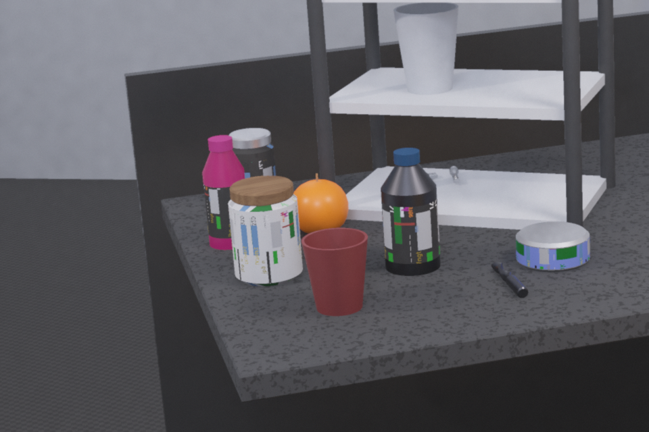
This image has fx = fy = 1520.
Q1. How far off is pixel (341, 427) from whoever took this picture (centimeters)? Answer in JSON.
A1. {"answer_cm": 255}

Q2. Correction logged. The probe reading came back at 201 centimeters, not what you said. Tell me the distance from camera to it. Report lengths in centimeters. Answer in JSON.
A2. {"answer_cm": 201}

